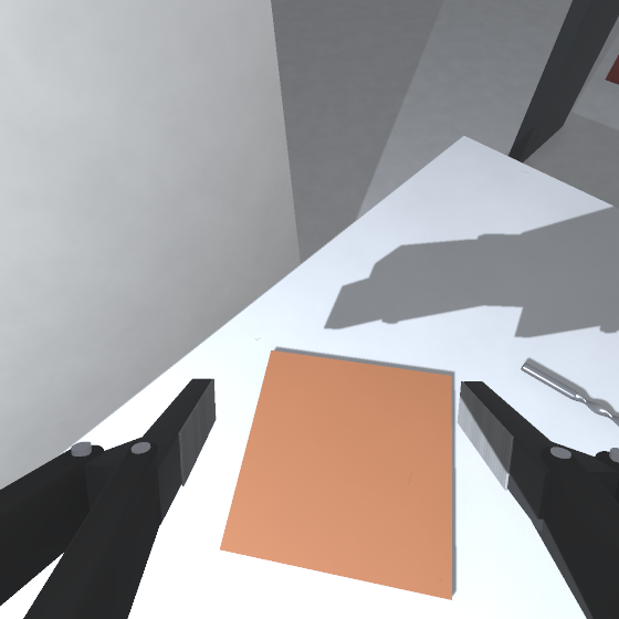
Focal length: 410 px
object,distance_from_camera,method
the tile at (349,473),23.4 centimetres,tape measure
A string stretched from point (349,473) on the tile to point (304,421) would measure 4 centimetres.
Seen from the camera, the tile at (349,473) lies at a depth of 23.4 centimetres.
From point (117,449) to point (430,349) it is 20.8 centimetres.
